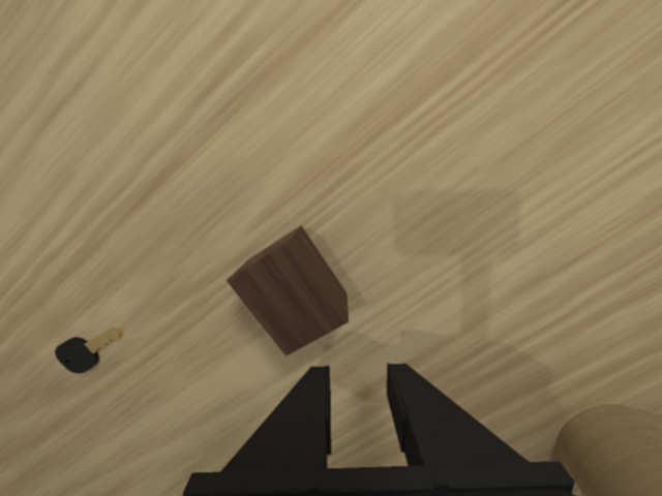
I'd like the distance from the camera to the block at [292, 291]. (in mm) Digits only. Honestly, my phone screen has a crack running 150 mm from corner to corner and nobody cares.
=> 122
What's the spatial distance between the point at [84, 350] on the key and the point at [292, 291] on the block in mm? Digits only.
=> 157
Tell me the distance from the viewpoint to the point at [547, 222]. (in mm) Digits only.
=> 144
